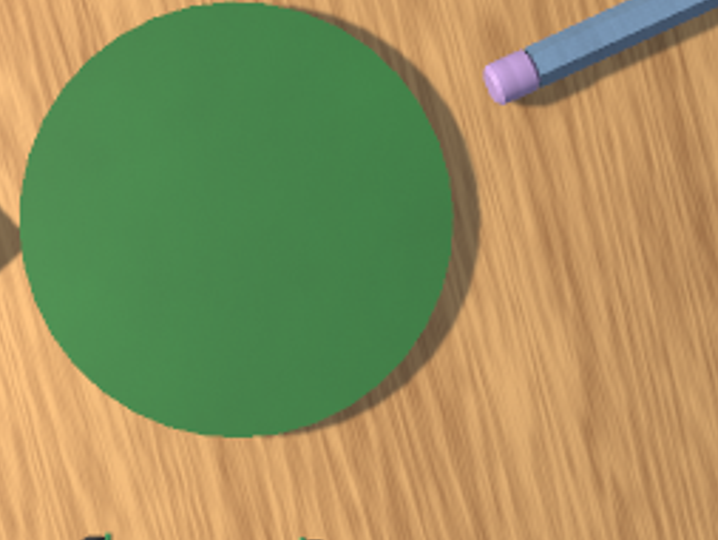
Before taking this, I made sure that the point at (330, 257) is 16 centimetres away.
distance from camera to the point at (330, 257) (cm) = 16
